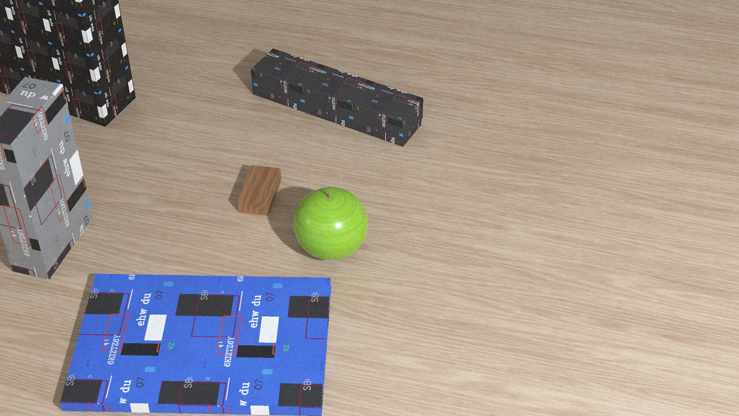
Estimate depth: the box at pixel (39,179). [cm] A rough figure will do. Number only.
110

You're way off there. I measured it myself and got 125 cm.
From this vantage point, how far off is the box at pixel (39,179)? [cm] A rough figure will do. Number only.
125

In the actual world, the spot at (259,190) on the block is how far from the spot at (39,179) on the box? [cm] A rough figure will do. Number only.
26

